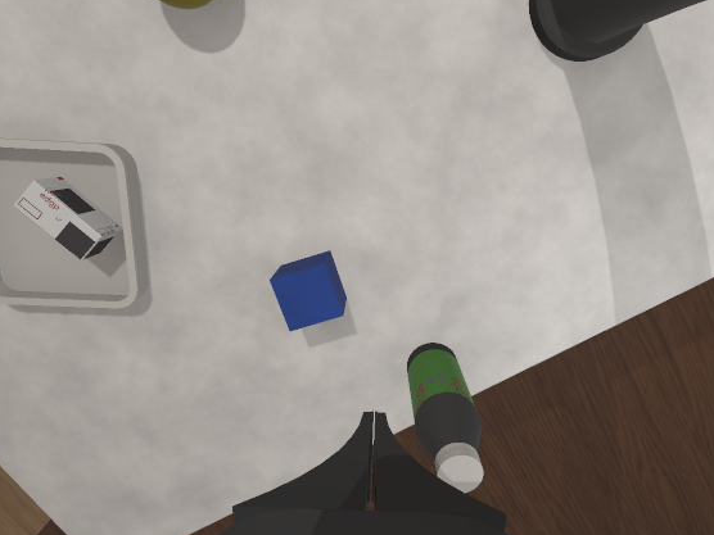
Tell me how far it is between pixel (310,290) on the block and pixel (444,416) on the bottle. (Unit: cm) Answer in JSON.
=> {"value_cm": 14}
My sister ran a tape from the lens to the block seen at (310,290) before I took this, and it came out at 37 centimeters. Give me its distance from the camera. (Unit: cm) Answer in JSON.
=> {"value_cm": 37}
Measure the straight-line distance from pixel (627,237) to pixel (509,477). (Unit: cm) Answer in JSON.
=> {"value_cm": 103}
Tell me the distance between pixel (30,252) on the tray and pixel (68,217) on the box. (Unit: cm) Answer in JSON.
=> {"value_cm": 8}
